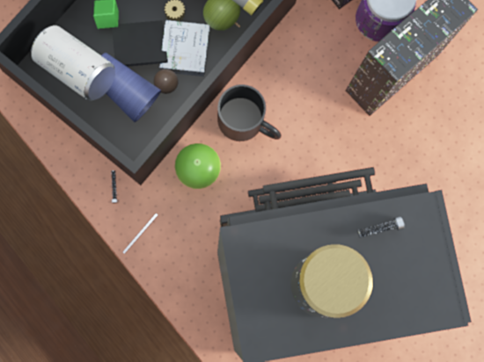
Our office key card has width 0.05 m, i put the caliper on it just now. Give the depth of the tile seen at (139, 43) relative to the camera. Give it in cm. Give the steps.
True span ≈ 7.9 cm
Opposite edges: (114, 46), (162, 41)
Span in pixels = sqrt((162 - 114)^2 + (46 - 41)^2) = 48 px
Focal length ≈ 890 px
Depth = focal length * true span / span in pixels = 890 * 7.9 / 48 = 146.5 cm
